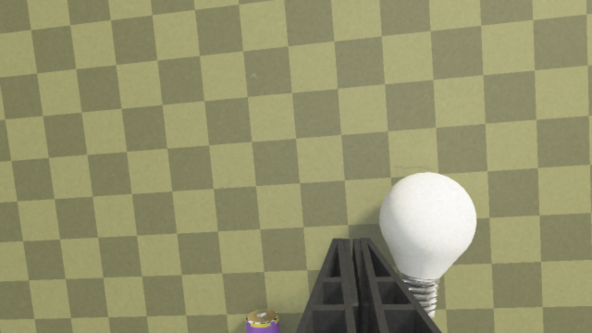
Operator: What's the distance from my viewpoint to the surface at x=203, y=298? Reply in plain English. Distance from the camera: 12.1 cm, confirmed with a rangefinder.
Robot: 12.1 cm from the camera.
